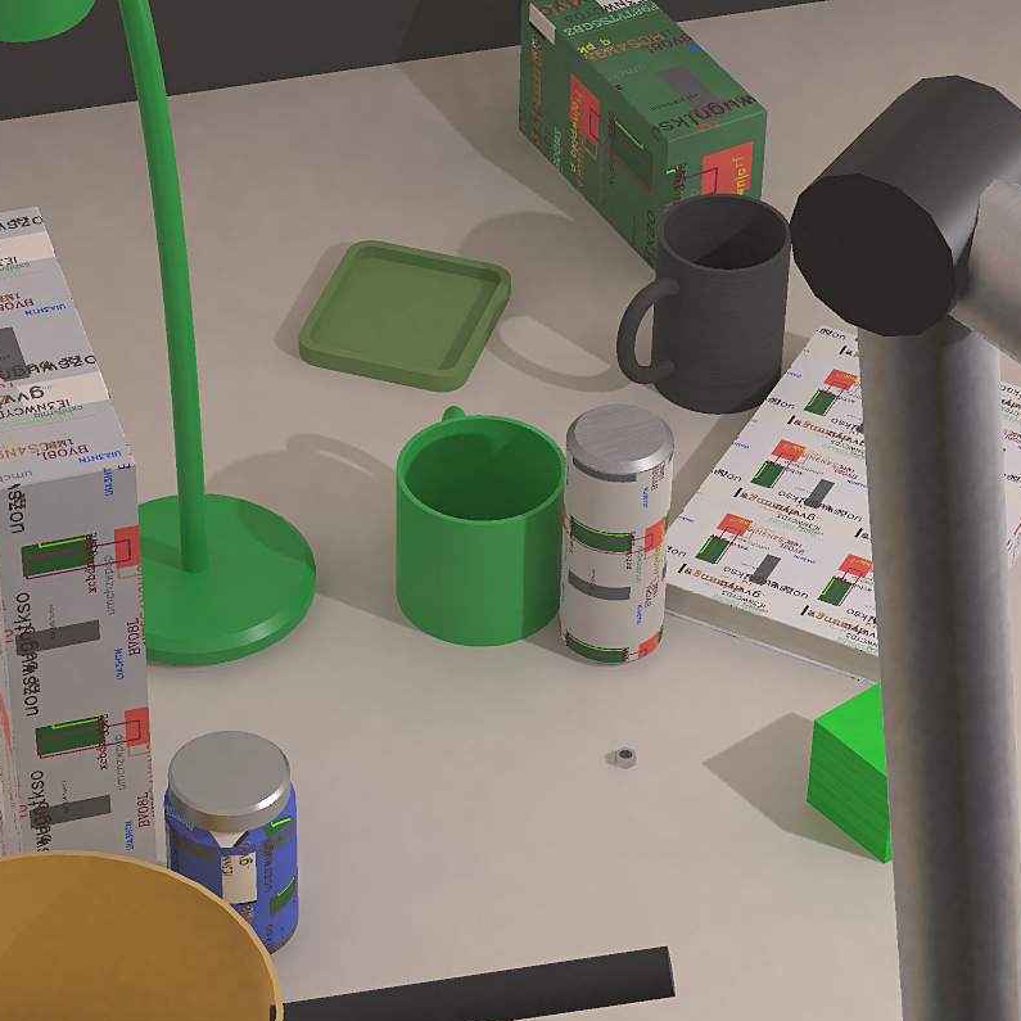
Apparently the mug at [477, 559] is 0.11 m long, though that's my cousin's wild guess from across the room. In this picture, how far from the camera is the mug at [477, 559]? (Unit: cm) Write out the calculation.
True size ≈ 11.9 cm
Endpoints: (474, 645), (482, 415)
Apparent size = √((482 - 474)² + (645 - 415)²) = 230 px
Focal length ≈ 4090 px
Depth = focal length × true size / apparent size = 4090 × 11.9 / 230 = 211.6 cm
